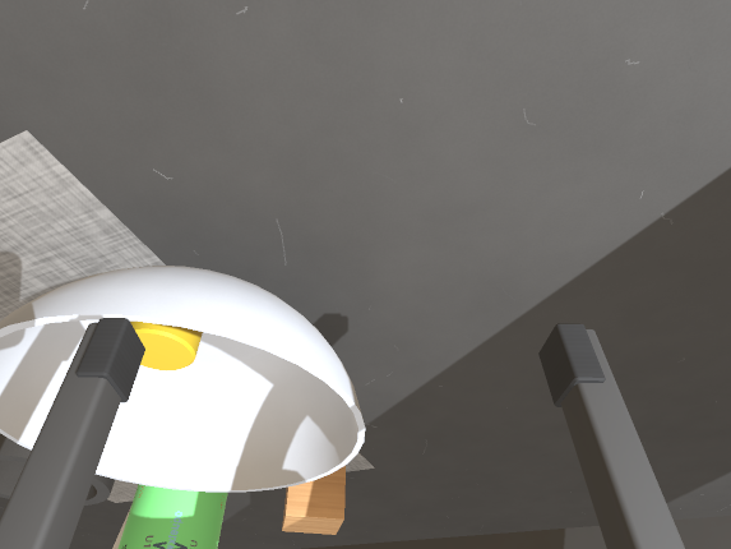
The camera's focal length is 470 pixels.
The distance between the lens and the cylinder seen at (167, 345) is 20.5 centimeters.
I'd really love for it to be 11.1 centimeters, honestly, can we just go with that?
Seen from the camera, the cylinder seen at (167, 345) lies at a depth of 20.5 centimeters.
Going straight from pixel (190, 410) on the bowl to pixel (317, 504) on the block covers 14.1 centimeters.
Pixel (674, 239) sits 20 centimeters from the camera.
